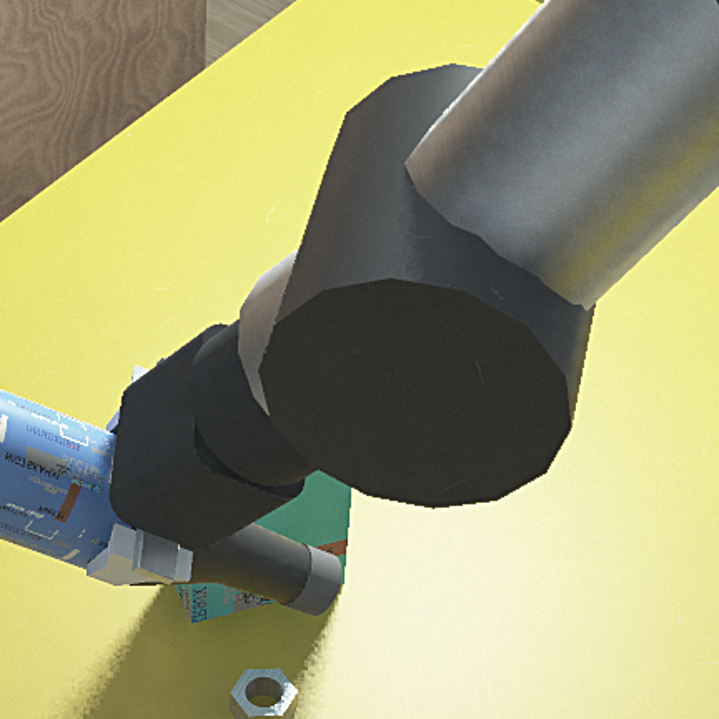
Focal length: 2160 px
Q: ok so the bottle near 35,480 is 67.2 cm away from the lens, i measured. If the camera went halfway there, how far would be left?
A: That comes to 33.6 cm.
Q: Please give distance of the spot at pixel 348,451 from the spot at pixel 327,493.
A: Straight line: 32.5 cm.
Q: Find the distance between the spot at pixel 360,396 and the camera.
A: The camera is 55.9 cm from the spot at pixel 360,396.
